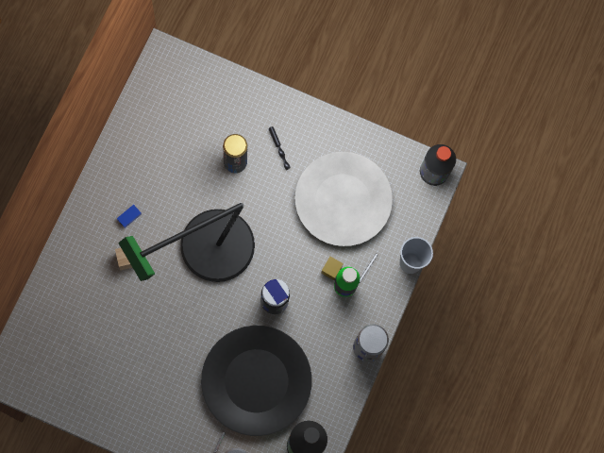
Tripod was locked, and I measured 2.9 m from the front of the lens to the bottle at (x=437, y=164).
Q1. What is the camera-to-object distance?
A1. 2.9 m

